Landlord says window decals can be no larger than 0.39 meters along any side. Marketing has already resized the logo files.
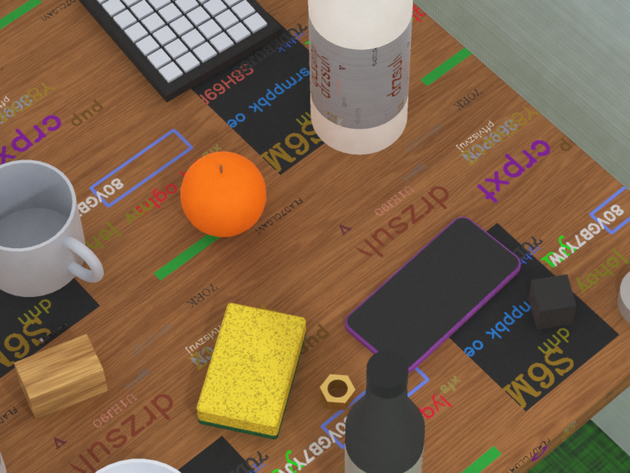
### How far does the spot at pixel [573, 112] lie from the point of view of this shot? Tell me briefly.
The camera sees the spot at pixel [573, 112] at a depth of 2.06 meters.

